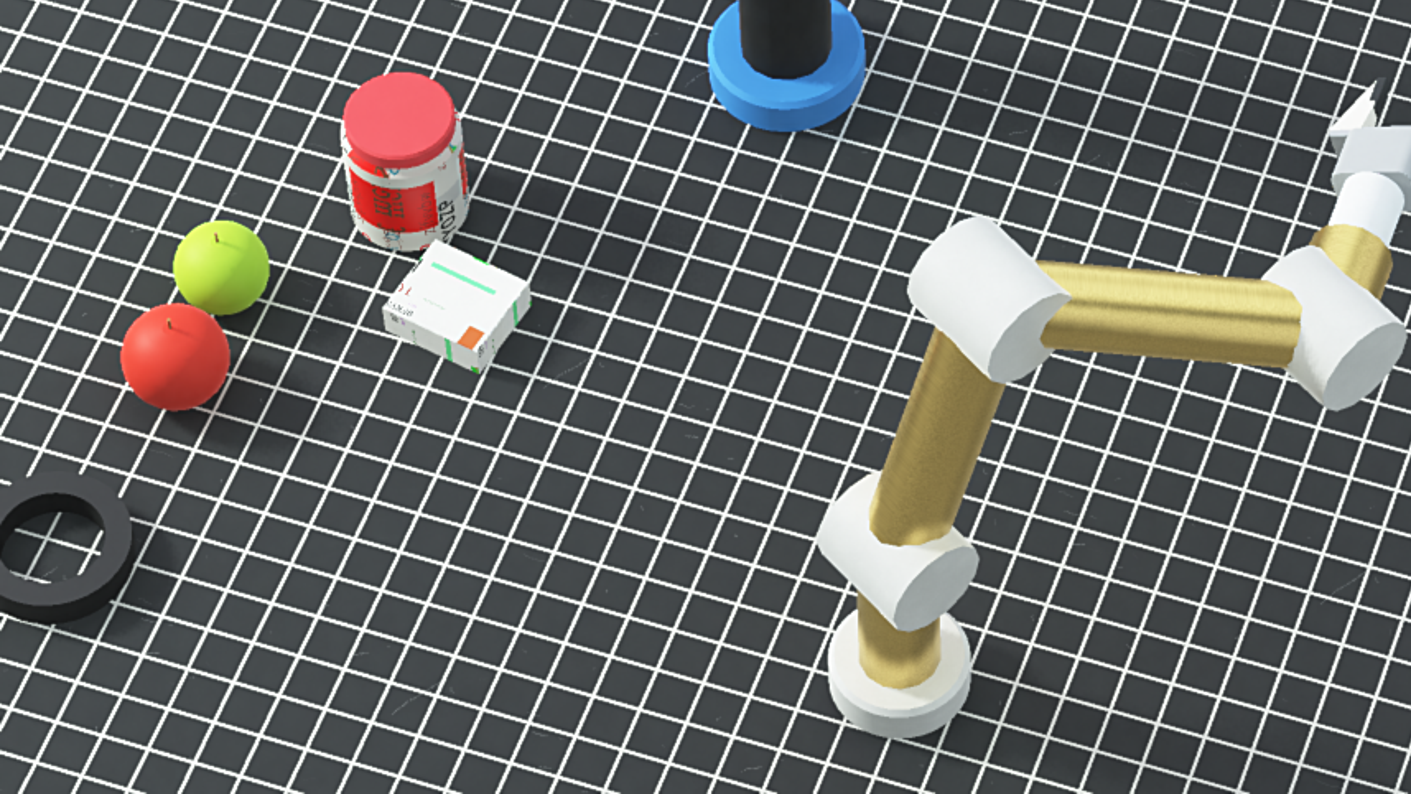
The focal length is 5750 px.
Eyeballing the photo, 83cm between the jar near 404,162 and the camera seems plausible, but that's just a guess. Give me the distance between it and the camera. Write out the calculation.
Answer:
True size ≈ 13.2 cm
Edge pixels: (392, 73), (417, 249)
Apparent size = √((417 - 392)² + (249 - 73)²) = 178 px
Depth = focal length × true size / apparent size = 5750 × 13.2 / 178 = 426.4 cm
